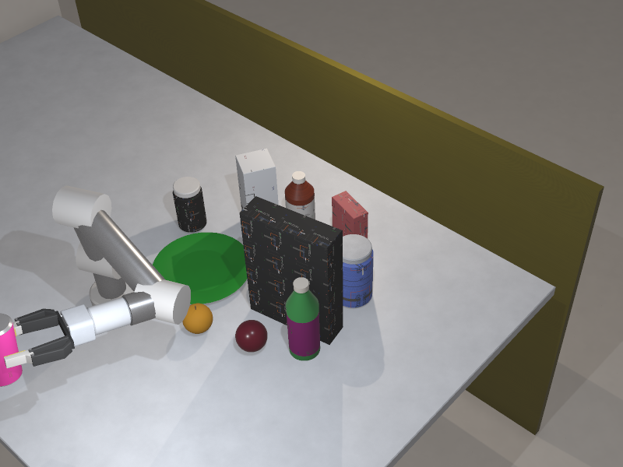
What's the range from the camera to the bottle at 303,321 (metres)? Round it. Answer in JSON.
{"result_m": 1.7}
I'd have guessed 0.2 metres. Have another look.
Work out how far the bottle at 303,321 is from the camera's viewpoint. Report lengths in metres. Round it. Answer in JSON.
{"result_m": 1.7}
